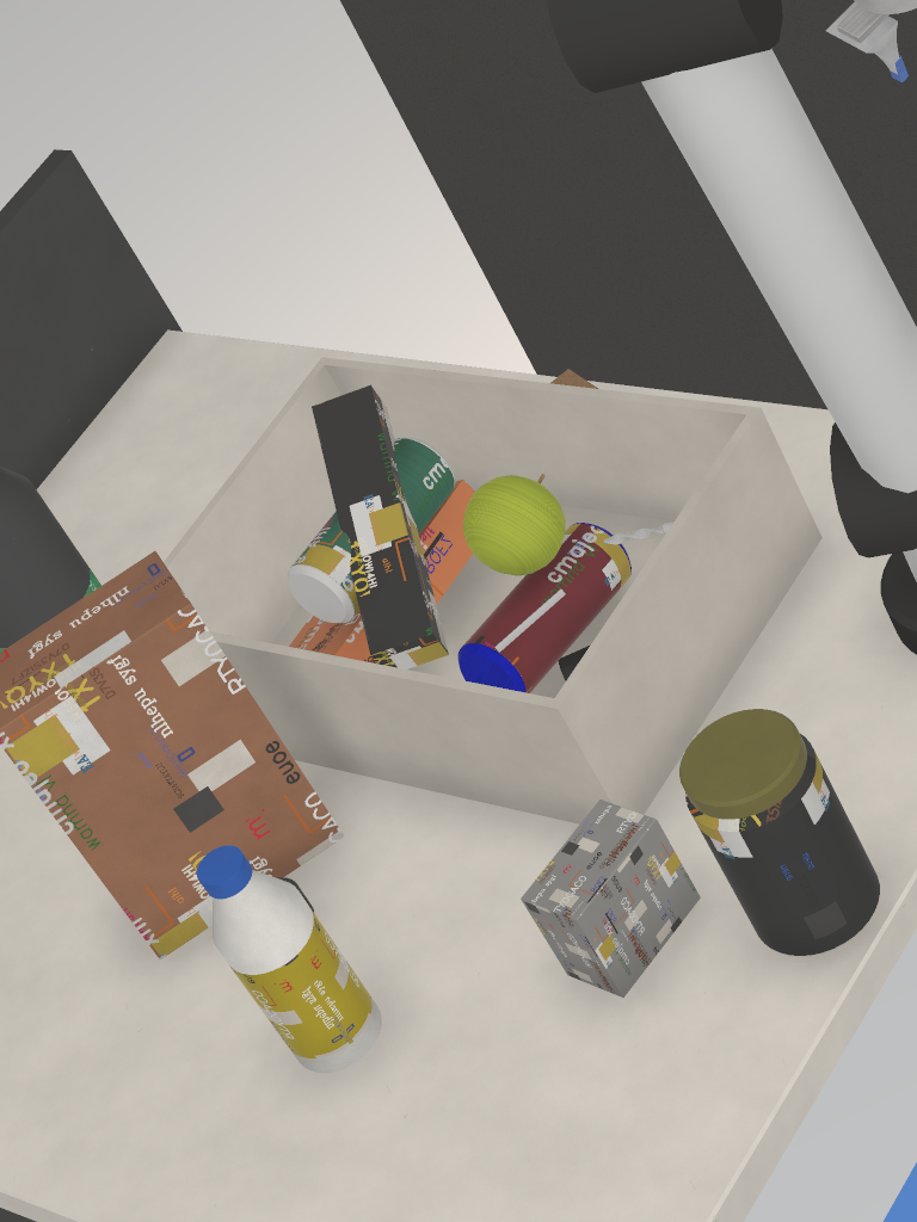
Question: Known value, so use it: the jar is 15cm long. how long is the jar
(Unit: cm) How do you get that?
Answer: Real span ~ 15.0 cm (given)
Answer: 15.0 cm
